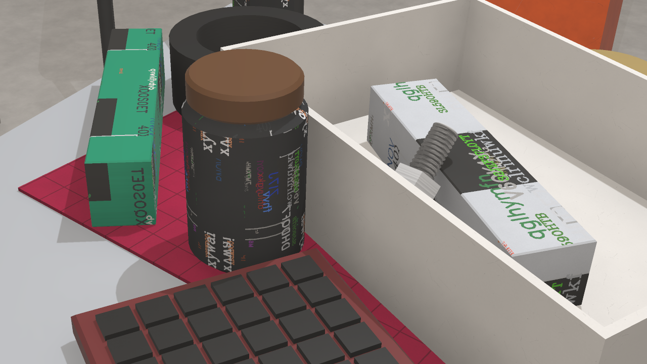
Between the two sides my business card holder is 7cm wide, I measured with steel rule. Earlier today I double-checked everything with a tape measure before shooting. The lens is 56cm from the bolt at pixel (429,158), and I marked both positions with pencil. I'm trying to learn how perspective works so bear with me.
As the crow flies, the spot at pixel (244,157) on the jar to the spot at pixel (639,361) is 23cm.
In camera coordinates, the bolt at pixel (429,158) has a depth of 56cm.
